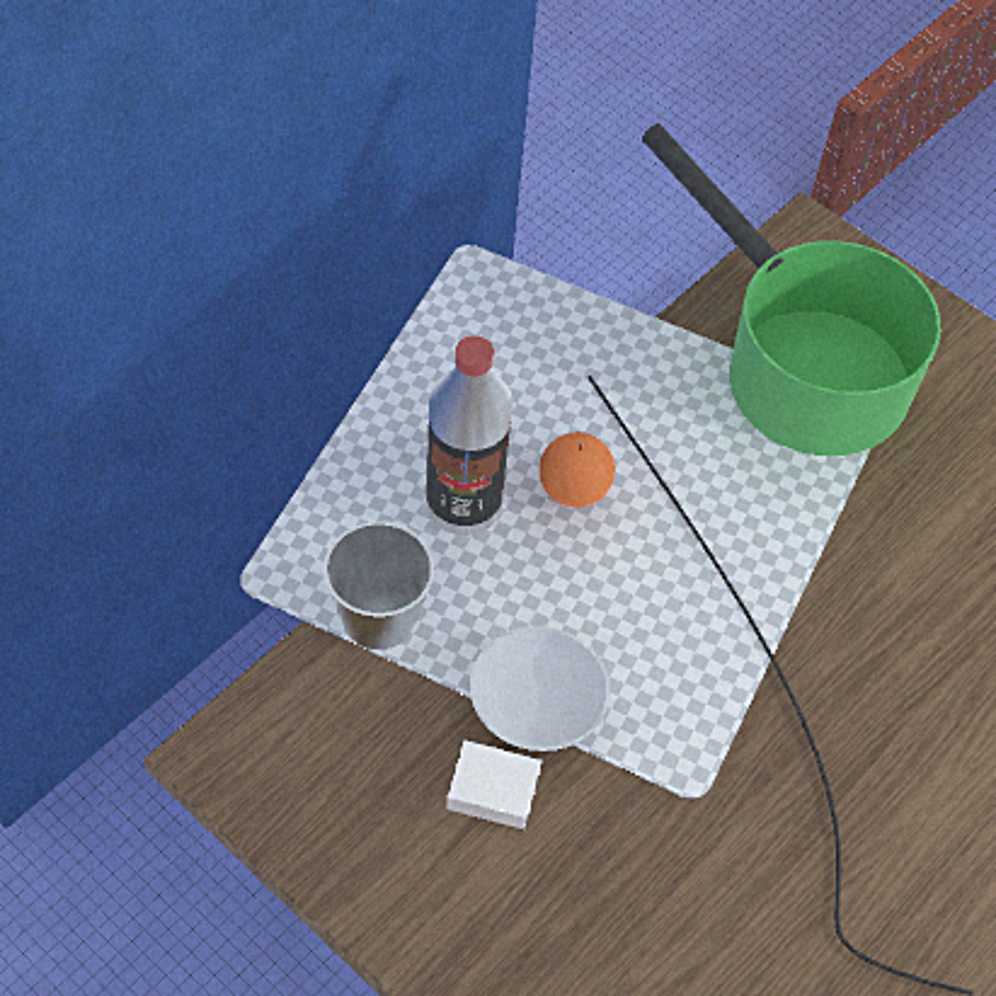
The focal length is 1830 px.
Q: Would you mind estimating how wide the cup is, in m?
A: ~0.08 m
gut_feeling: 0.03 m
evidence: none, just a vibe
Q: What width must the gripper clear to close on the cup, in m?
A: ~0.08 m
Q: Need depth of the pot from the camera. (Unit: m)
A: ~1.7 m
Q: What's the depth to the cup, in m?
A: ~1.55 m
